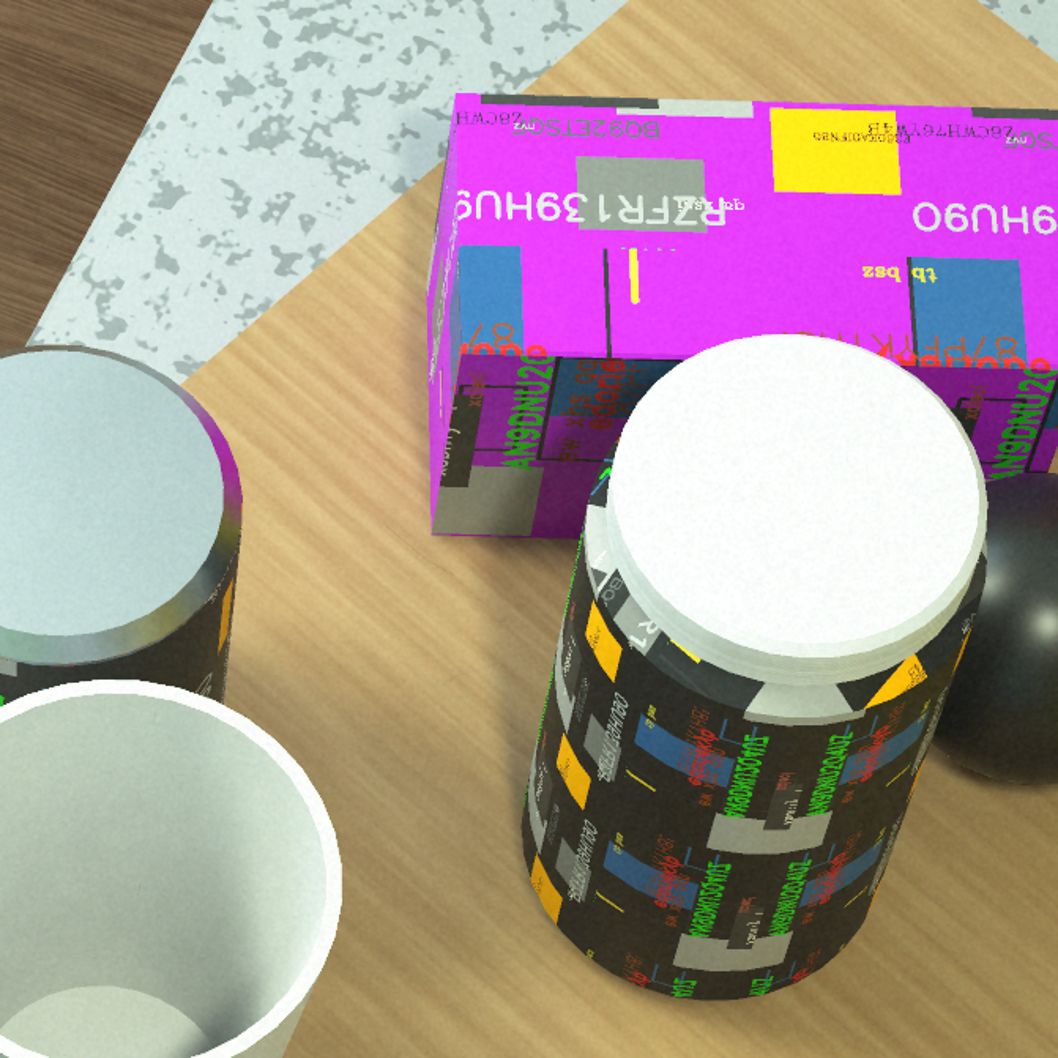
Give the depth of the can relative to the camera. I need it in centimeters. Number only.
104.8
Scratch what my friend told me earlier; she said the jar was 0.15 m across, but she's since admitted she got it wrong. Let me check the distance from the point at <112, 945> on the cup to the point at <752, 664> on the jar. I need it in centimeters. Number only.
17.1
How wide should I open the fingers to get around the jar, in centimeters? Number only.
7.5
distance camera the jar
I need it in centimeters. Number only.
100
